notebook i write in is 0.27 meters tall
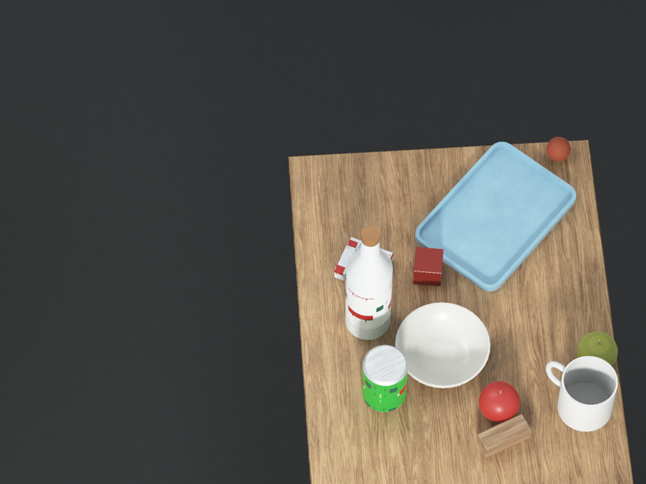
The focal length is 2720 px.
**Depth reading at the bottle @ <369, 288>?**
4.42 meters

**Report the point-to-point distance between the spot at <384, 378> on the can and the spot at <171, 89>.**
1.65 meters

